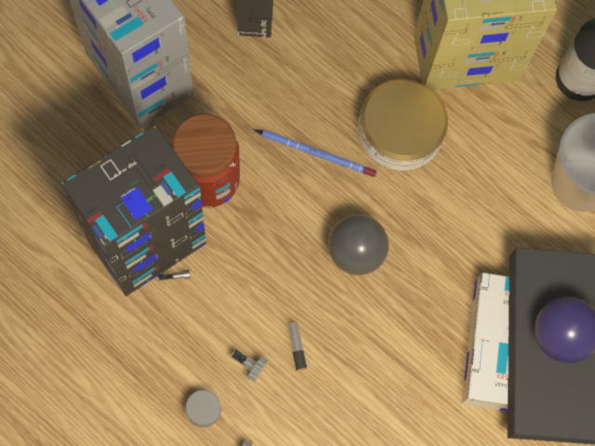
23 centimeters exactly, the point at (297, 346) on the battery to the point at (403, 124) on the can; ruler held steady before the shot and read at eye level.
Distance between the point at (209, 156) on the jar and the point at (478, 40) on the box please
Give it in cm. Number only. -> 26.4
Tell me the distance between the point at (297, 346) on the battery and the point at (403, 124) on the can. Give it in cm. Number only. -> 23
